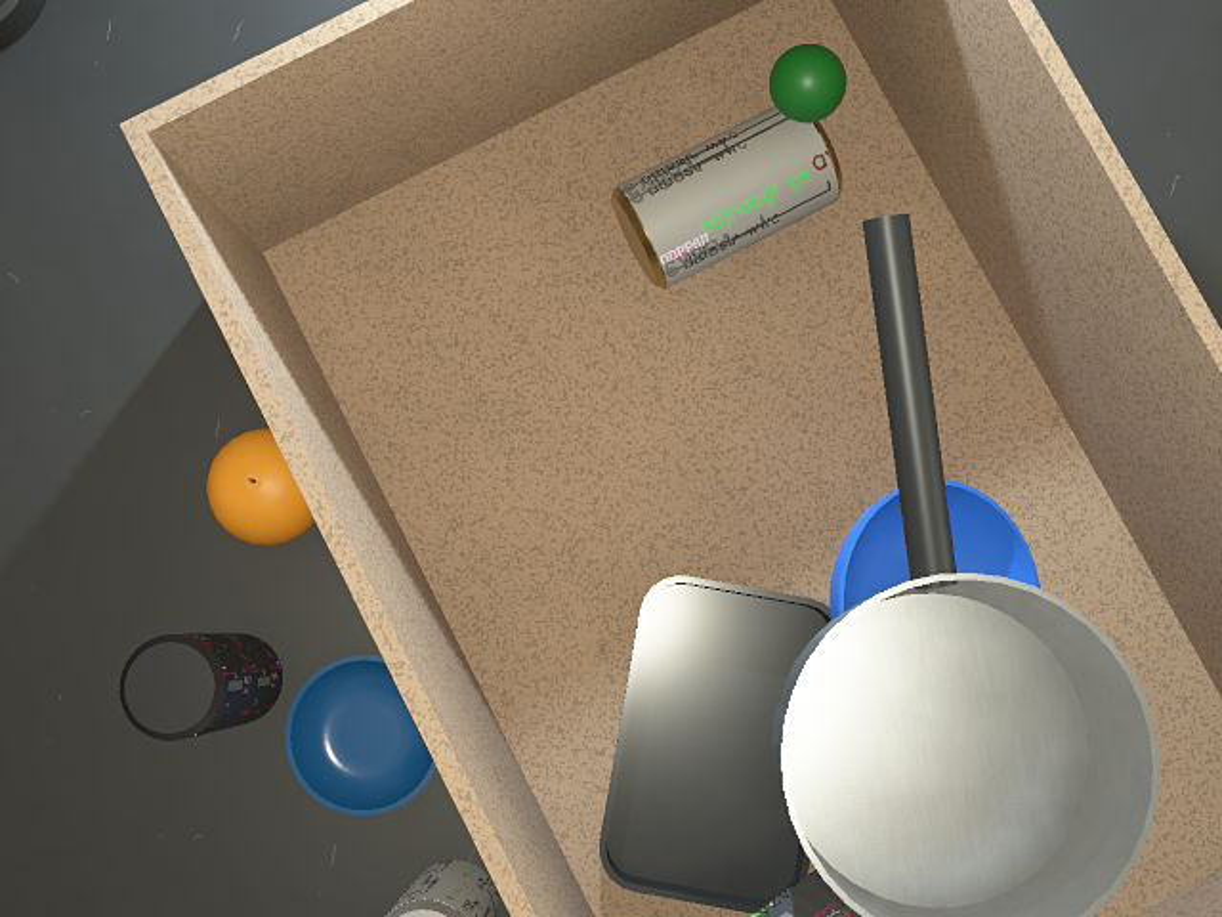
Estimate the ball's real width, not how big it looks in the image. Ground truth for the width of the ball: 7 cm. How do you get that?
Actual size ≈ 7.0 cm (from the question)
Answer: 7.0 cm
